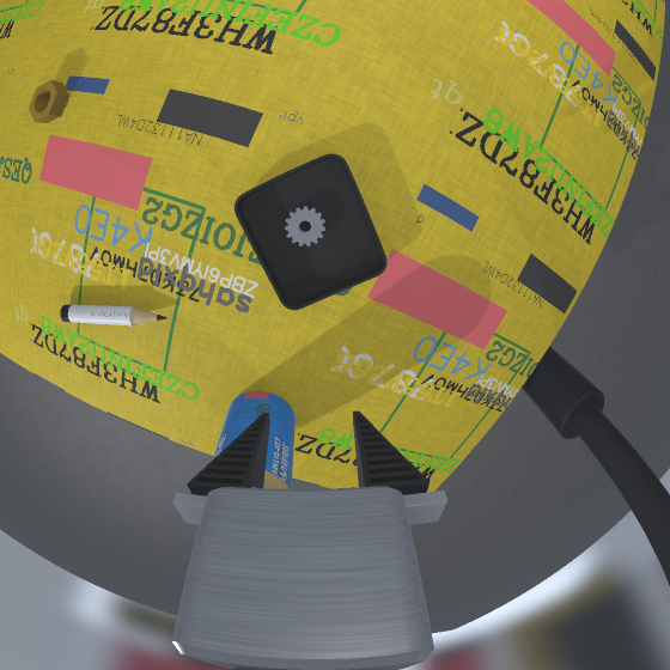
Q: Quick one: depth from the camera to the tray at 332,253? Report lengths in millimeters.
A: About 264 millimetres from the camera.
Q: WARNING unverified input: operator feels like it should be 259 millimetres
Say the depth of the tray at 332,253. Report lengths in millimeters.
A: Looks like 264 millimetres.
